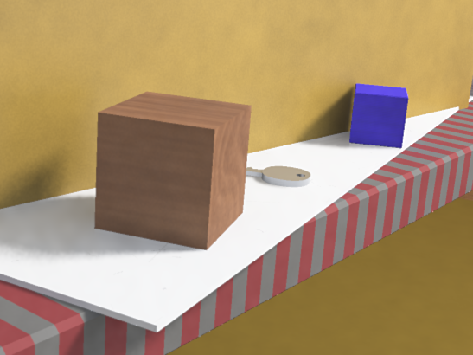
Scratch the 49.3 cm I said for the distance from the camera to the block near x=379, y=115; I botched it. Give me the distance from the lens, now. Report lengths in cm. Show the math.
Physical size: about 2.7 cm
Edge pixels: (352, 112), (406, 118)
Size in pixels = sqrt((406 - 352)^2 + (118 - 112)^2) = 54 px
Focal length: about 820 px
Depth = focal length * physical size / size in pixels = 820 * 2.7 / 54 = 41.0 cm
